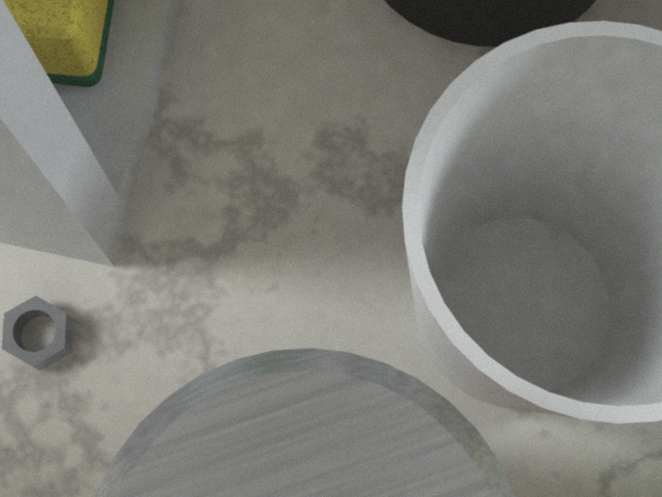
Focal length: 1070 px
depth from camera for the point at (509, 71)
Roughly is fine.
Looks like 8 inches.
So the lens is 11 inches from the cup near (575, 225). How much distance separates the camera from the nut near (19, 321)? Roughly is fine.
It's 11 inches away.
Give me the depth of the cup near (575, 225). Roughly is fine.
The answer is 11 inches.
